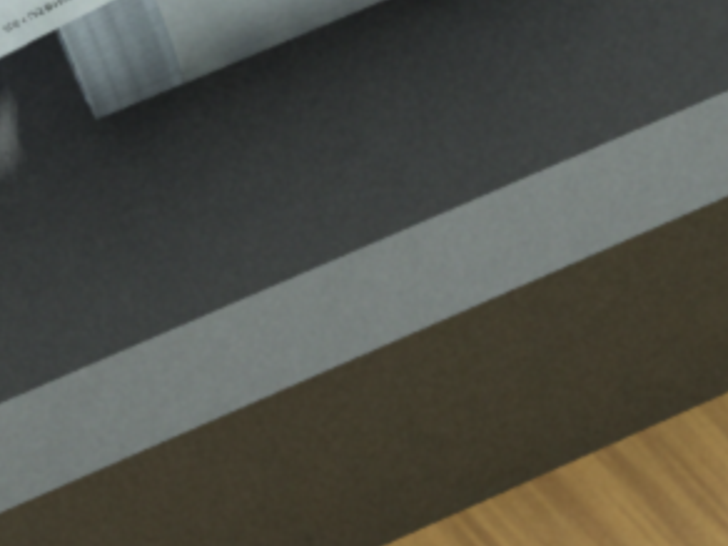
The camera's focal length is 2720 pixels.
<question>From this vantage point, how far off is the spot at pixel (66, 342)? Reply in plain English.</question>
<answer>0.436m or so.</answer>
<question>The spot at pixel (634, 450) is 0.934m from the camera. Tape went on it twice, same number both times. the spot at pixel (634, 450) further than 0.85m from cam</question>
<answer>Yes.</answer>
